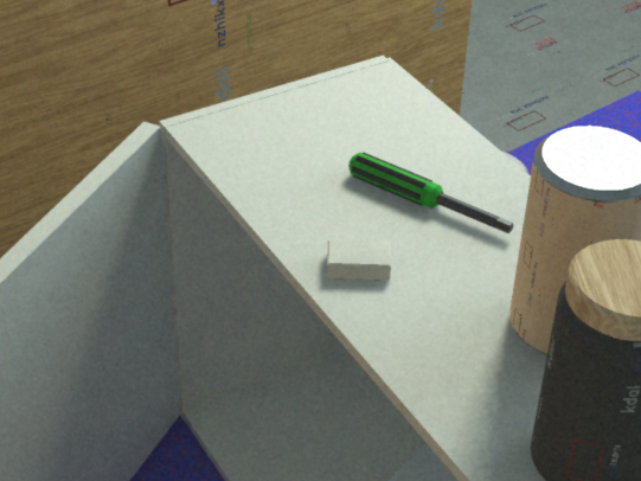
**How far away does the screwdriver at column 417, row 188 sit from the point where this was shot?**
approx. 837 mm

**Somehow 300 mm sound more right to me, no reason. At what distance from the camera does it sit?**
approx. 837 mm

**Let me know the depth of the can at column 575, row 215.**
approx. 670 mm

